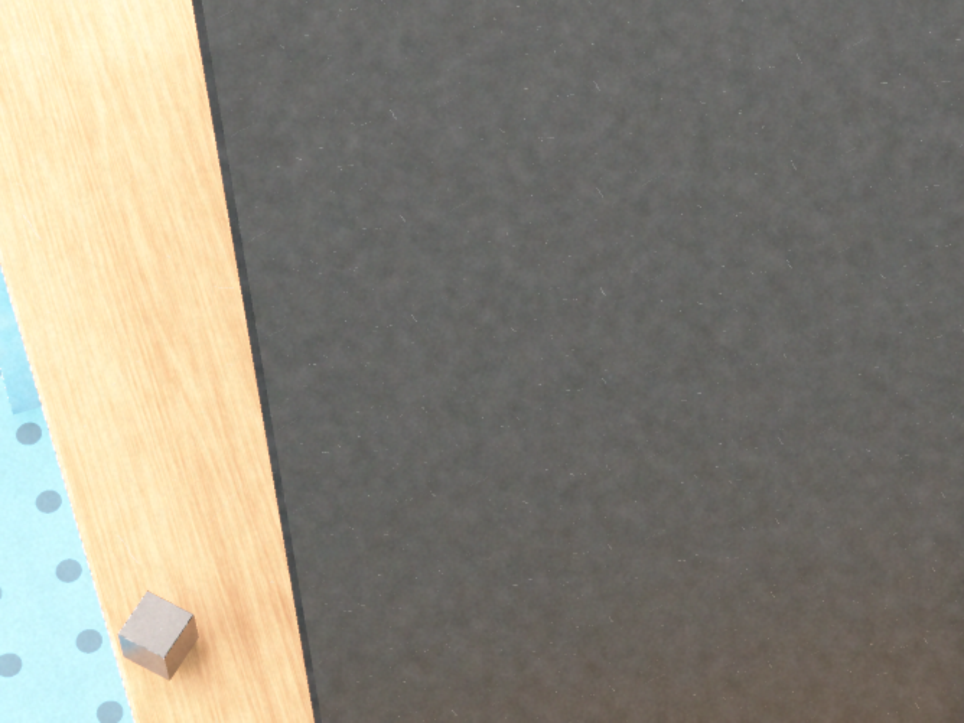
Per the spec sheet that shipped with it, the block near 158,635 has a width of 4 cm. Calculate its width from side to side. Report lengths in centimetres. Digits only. 4
